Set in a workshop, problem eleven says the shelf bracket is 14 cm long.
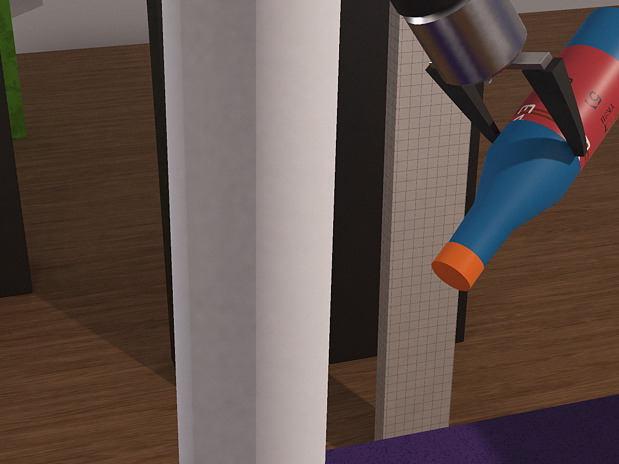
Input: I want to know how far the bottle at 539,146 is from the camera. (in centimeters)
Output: 67.8 cm.
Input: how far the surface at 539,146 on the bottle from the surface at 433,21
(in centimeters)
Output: 12.1 cm.
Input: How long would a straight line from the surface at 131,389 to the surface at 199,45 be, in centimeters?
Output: 203.5 cm.
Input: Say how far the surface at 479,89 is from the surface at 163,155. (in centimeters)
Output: 69.6 cm.
